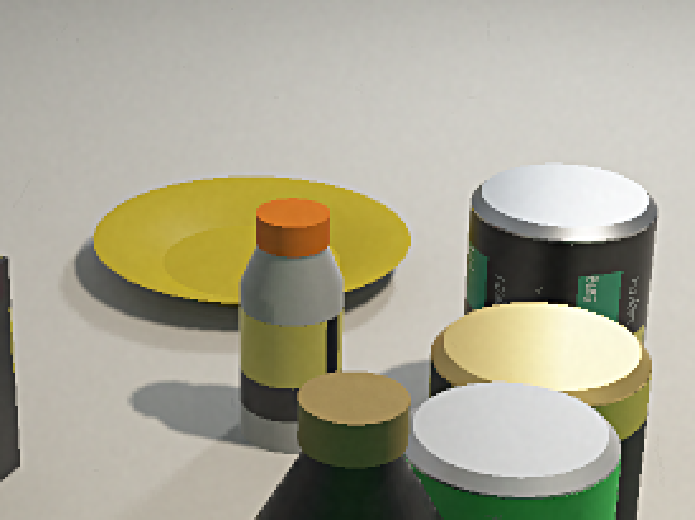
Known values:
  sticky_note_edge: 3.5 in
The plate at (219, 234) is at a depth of 39.3 in.
